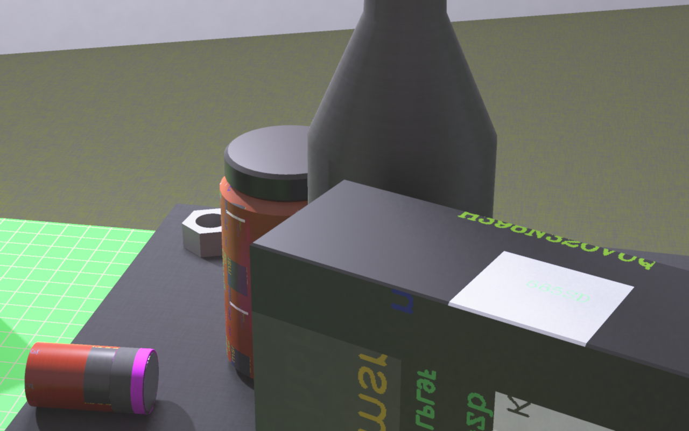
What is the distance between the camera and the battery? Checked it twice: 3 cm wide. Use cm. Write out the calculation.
Real span = 3.0 cm, as given
Opposite edges: (89, 410), (93, 345)
Apparent span = √((93 − 89)² + (410 − 345)²) = 65 px
Focal length ≈ 1340 px
Distance = focal length × real span / apparent span = 1340 × 3.0 / 65 = 61.8 cm
